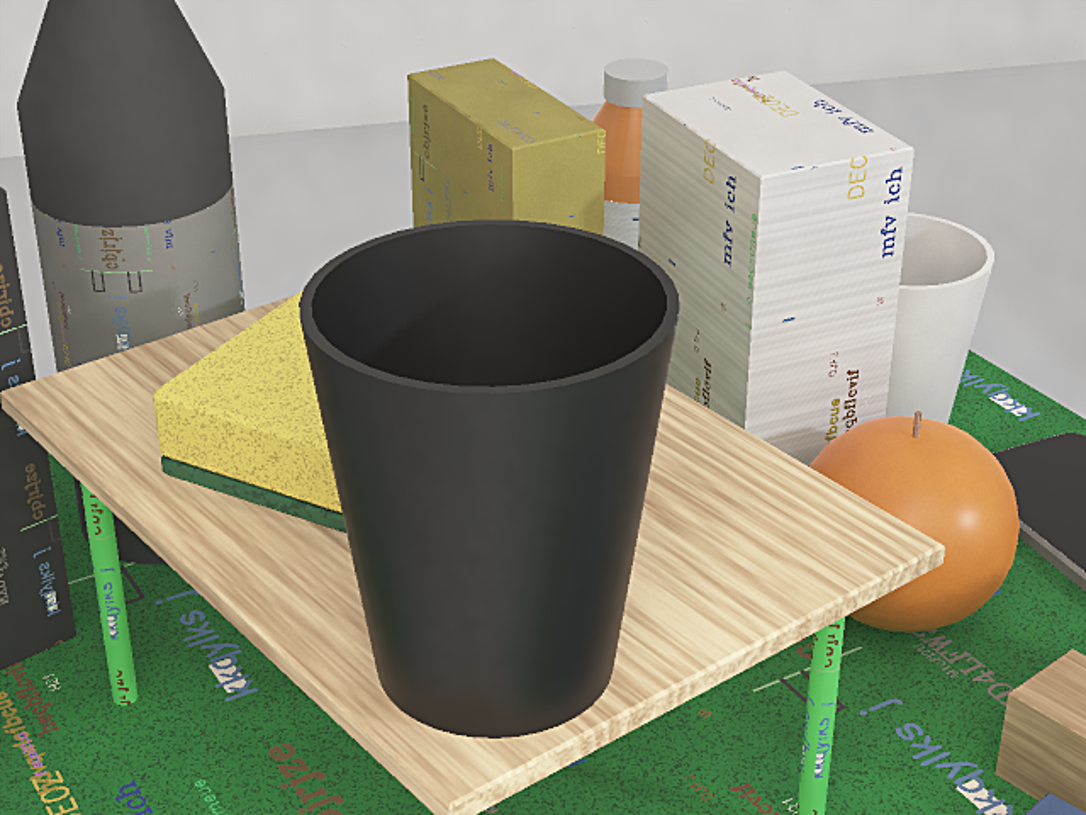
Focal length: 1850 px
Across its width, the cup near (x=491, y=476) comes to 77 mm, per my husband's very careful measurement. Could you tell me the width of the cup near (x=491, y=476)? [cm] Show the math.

True span ≈ 7.7 cm (as stated)
There's nothing to calculate: the width is 7.7 cm.
